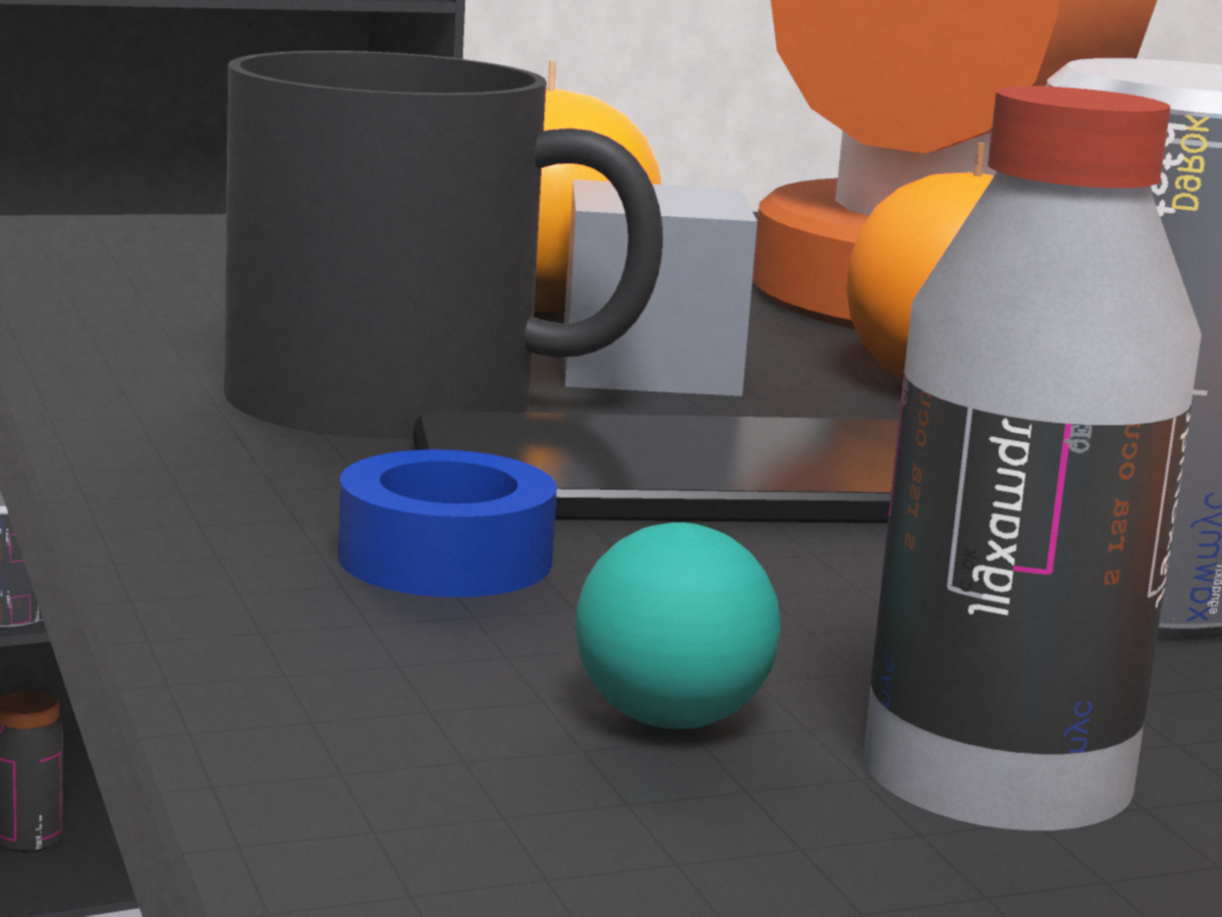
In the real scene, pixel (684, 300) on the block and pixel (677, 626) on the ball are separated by 266 millimeters, point to point.
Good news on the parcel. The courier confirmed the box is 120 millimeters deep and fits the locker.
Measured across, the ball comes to 39 millimeters.
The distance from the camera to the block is 657 millimeters.
